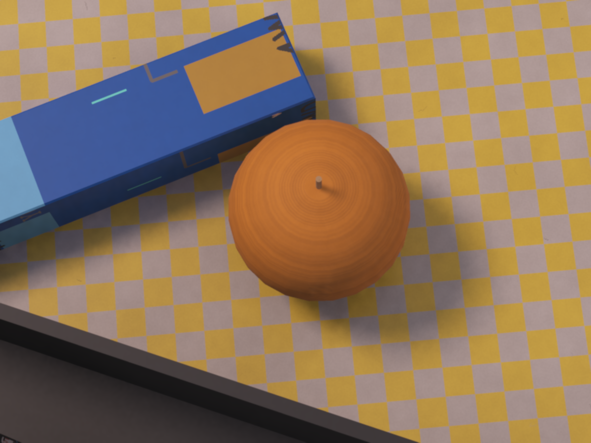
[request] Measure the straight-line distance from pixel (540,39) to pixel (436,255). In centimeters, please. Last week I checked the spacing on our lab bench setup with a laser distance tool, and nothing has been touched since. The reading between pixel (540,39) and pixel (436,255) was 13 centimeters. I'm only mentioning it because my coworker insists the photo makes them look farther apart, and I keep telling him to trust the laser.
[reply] In the real scene, pixel (540,39) and pixel (436,255) are separated by 13 centimeters, point to point.
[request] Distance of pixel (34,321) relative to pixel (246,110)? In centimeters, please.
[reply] Pixel (246,110) and pixel (34,321) are 15.1 centimeters apart.
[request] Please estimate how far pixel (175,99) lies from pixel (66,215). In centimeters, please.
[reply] Pixel (175,99) and pixel (66,215) are 8.1 centimeters apart.
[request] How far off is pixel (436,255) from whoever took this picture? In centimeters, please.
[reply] The range from the camera to pixel (436,255) is 73.3 centimeters.
